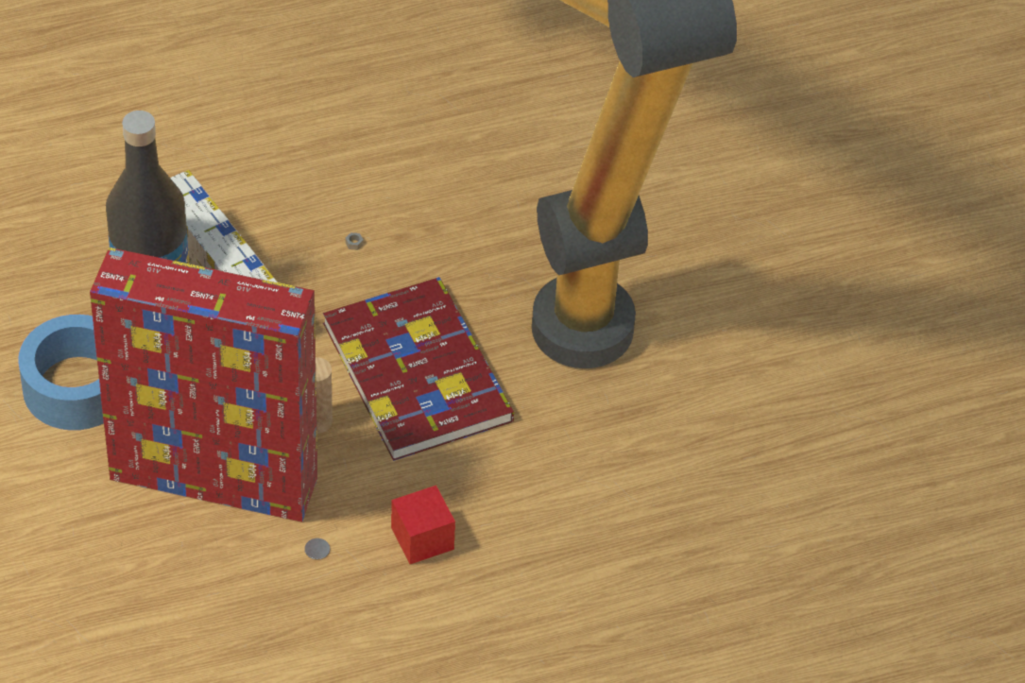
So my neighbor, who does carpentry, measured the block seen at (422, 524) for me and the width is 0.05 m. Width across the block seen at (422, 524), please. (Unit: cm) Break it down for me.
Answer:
Real span = 5.0 cm, as given
Answer: 5.0 cm
